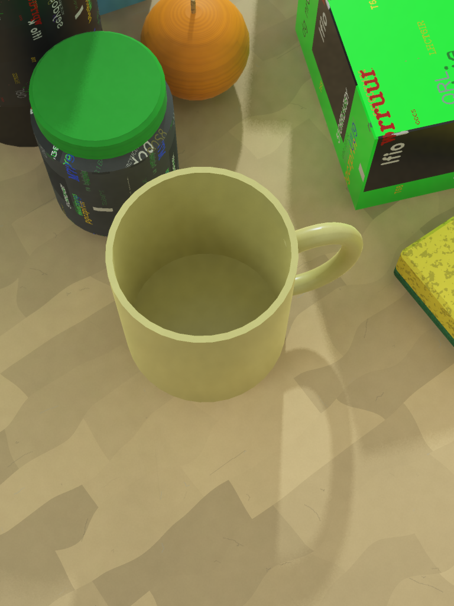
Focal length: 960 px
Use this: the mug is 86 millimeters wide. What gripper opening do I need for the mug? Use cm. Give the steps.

Physical size = 8.6 cm (from the question)
There's nothing to calculate: the width is 8.6 cm.
